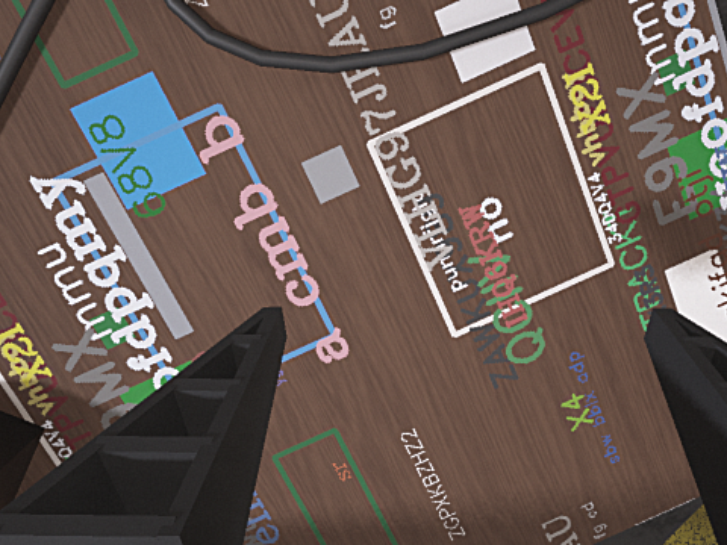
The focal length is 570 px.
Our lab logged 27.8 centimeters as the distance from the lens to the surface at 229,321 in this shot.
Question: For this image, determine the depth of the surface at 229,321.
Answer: 27.8 centimeters

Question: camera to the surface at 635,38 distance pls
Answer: 25.3 centimeters

